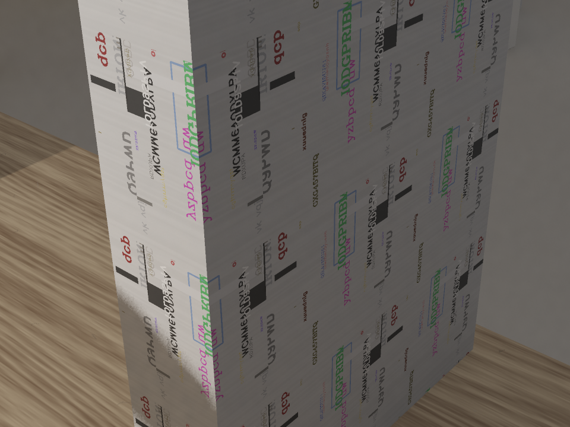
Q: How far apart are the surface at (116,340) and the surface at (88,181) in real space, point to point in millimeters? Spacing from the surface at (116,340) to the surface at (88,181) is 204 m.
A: 204 m can't be right. It looks like about 204 millimeters.
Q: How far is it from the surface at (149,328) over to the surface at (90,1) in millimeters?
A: about 131 millimeters
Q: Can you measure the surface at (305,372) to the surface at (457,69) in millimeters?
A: about 151 millimeters
